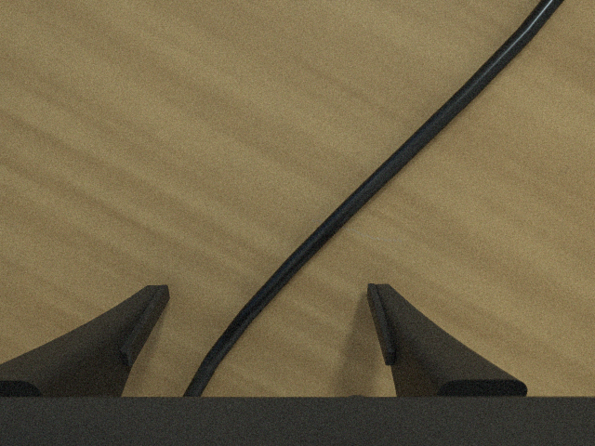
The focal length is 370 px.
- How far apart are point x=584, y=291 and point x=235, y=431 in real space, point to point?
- Approximately 4.3 inches.
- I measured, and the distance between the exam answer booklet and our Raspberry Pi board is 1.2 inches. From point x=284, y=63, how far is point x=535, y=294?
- It's about 3.8 inches.
